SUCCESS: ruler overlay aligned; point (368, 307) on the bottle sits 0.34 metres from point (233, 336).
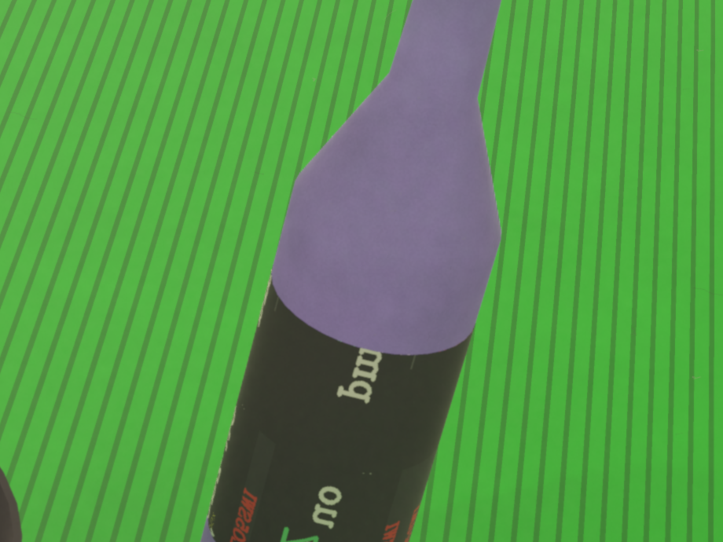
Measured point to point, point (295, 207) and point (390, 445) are 0.113 metres apart.
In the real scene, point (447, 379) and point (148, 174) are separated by 0.451 metres, point to point.
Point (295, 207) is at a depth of 1.375 metres.
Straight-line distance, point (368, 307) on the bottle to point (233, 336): 0.34 metres.
